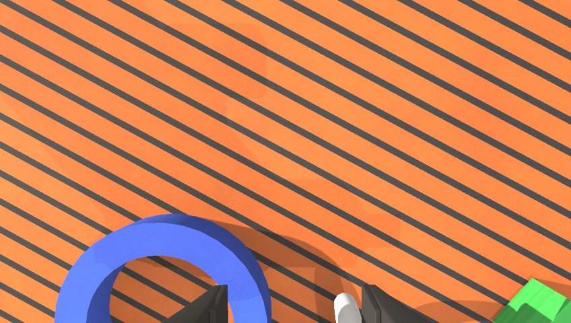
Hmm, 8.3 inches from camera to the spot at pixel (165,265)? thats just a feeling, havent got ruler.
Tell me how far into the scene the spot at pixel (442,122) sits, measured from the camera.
I'd say 8.2 inches.

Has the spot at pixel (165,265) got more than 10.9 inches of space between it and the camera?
Nope.

